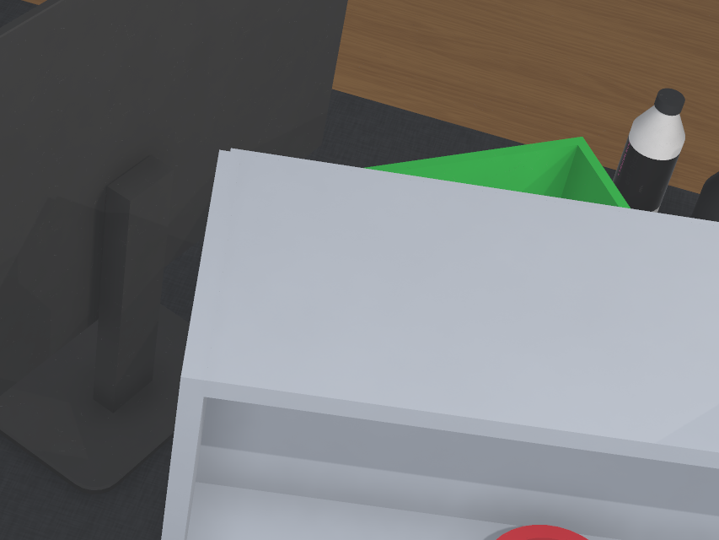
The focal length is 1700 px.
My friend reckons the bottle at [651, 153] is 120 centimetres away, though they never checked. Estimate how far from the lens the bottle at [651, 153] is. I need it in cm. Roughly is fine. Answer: 182 centimetres
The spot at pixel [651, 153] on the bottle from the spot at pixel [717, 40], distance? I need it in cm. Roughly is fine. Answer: 176 centimetres
